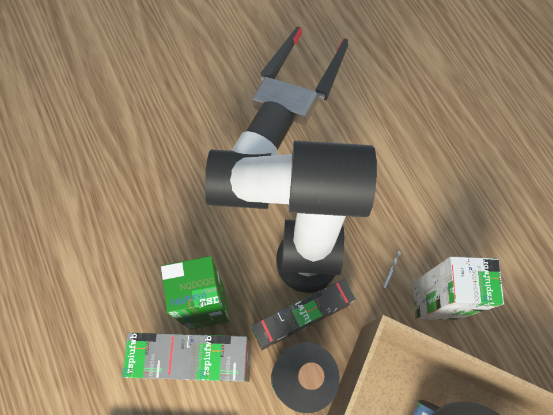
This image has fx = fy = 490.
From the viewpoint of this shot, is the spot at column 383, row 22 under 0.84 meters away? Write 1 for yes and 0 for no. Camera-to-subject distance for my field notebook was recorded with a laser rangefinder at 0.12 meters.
0
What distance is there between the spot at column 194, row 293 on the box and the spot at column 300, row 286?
0.25 meters
